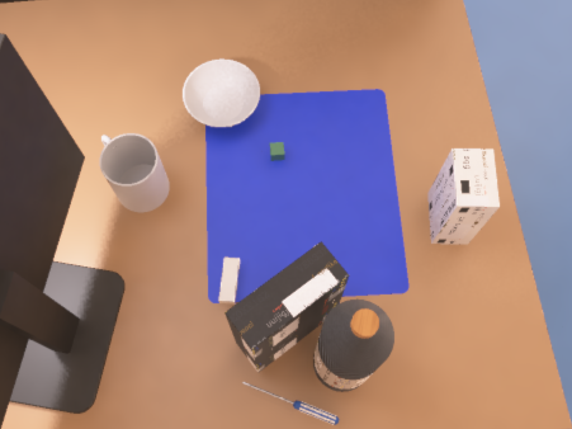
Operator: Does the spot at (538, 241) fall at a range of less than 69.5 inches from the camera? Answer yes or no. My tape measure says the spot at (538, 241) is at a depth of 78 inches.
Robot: no
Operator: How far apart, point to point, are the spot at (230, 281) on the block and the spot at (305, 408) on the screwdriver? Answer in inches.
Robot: 8.8 inches
